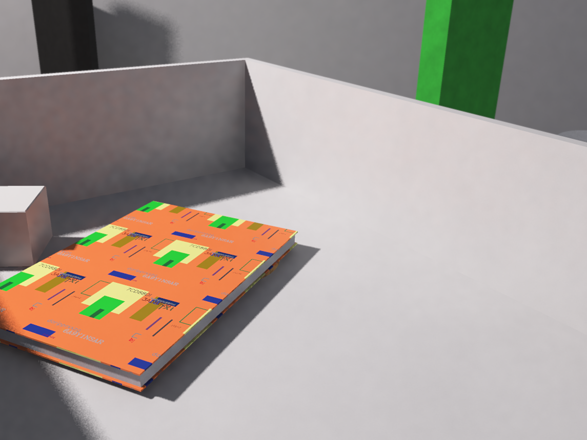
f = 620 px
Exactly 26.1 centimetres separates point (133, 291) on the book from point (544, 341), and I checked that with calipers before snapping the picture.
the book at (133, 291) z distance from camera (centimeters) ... 39.6
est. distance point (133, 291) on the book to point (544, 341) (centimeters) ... 26.1
